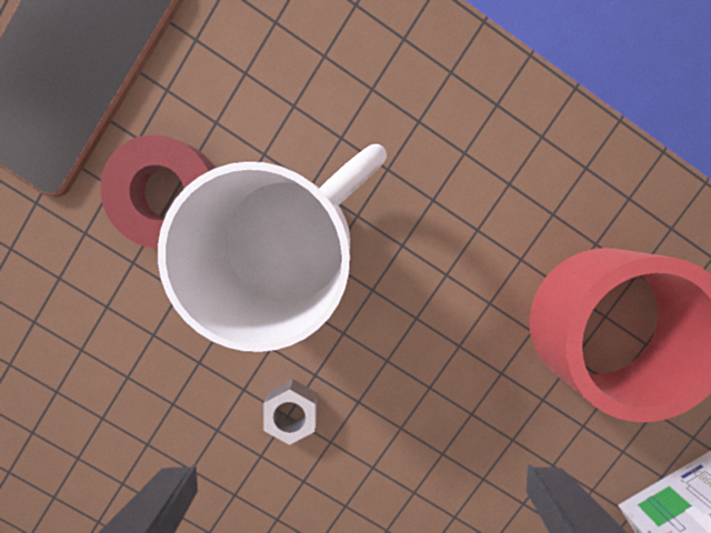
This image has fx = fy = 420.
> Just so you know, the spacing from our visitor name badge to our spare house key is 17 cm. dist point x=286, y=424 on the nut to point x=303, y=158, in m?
~0.172 m.
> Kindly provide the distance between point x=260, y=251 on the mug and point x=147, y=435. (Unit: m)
~0.15 m.
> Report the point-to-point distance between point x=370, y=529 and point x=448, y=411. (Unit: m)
~0.102 m.
